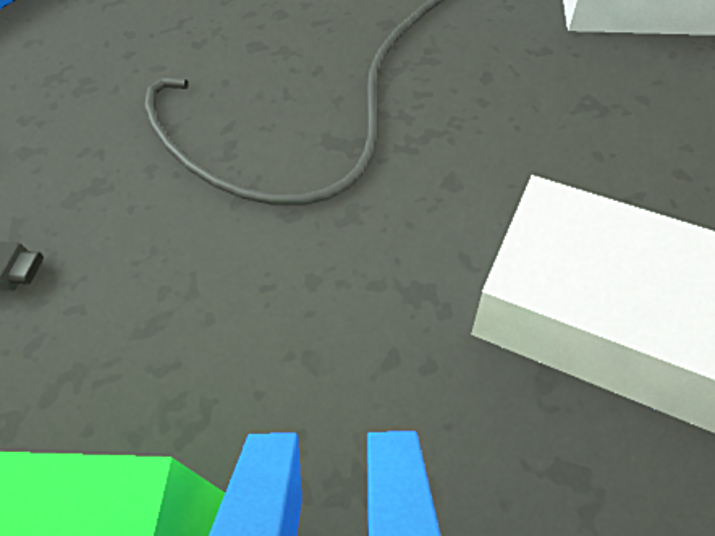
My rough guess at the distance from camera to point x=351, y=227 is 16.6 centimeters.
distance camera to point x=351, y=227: 19 centimeters
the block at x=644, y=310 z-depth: 13.6 centimeters
